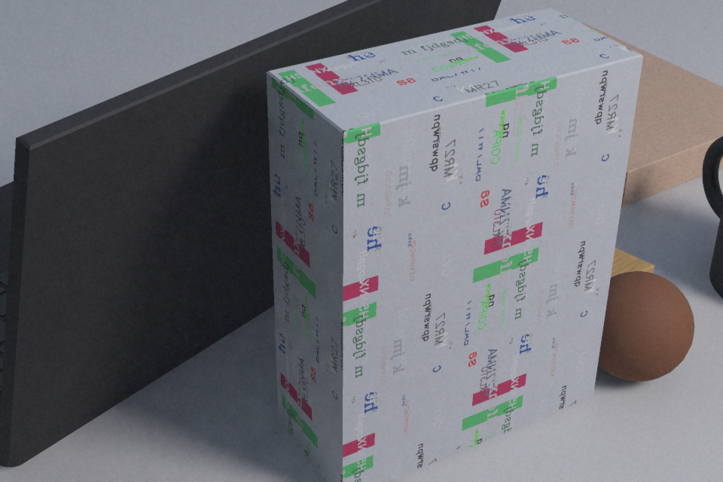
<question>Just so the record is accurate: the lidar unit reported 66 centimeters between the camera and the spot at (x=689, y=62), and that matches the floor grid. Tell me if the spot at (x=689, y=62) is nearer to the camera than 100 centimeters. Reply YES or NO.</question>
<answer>YES</answer>
